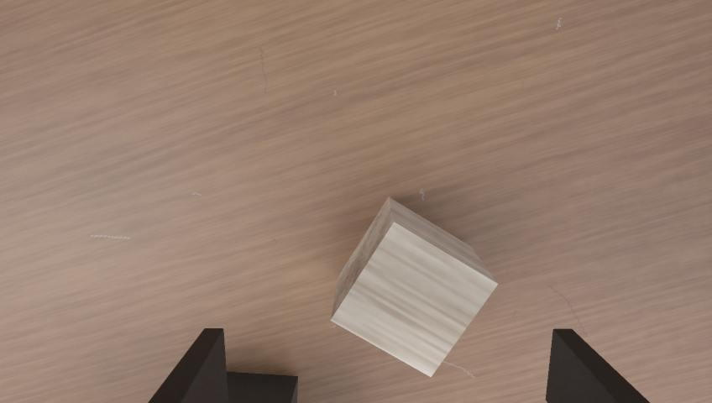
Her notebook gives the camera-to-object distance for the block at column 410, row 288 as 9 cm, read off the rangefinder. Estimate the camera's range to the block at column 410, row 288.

9 cm

